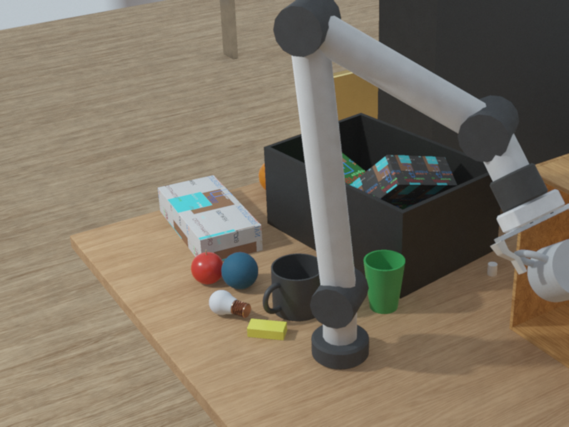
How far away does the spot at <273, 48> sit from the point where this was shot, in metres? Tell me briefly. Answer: Roughly 5.33 m from the viewpoint.
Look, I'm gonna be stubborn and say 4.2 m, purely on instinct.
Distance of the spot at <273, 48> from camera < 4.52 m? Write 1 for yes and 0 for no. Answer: 0
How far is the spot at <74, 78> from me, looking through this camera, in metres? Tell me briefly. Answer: Approximately 4.99 m.
